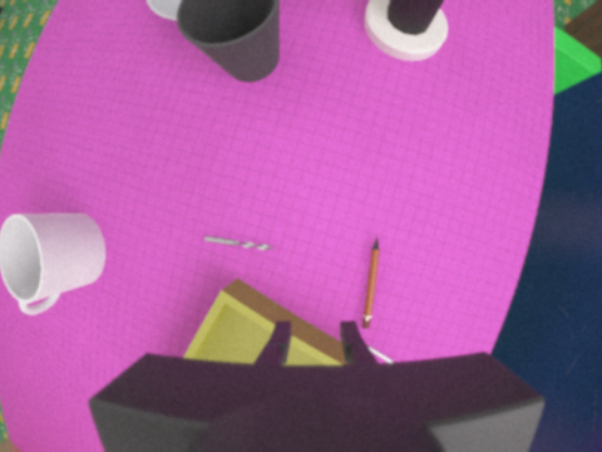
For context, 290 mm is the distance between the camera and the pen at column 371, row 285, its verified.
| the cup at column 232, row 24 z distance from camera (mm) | 266 |
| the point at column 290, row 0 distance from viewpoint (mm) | 291 |
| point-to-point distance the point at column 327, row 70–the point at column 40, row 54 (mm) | 443 |
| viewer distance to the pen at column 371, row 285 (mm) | 290 |
